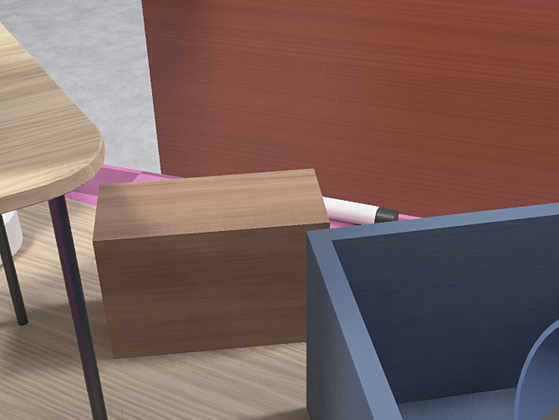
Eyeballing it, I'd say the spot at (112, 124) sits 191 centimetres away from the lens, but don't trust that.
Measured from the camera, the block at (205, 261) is 47 centimetres away.
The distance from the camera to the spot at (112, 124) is 228 centimetres.
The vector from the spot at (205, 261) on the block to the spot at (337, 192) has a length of 52 centimetres.
